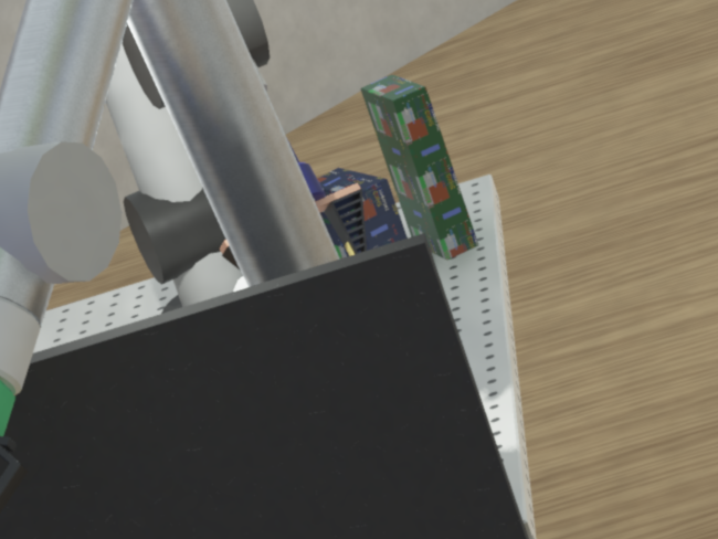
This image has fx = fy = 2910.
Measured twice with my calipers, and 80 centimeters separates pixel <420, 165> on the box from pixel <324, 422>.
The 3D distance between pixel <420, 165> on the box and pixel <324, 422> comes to 80 centimeters.
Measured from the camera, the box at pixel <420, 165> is 284 centimeters away.
